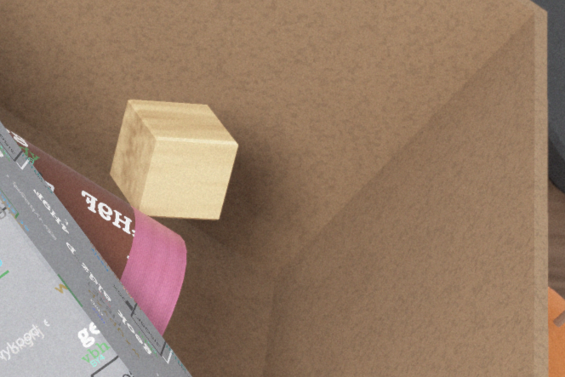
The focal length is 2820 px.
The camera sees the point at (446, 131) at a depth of 757 millimetres.
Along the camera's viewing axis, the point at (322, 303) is 766 millimetres out.
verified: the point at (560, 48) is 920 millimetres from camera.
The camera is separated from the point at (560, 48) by 920 millimetres.
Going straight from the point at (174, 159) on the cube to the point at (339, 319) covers 79 millimetres.
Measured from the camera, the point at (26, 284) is 538 millimetres away.
